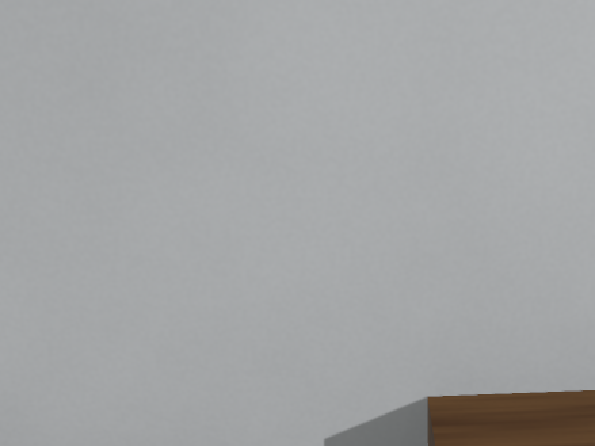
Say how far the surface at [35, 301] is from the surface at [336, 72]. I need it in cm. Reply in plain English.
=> About 5 centimeters, straight-line.
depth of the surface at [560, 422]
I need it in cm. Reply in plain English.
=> I'd estimate 10 centimeters.
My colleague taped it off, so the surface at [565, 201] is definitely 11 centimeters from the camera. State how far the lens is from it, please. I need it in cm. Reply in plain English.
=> The depth is 11 centimeters.
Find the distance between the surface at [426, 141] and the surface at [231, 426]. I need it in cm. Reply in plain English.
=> Straight line: 5 centimeters.
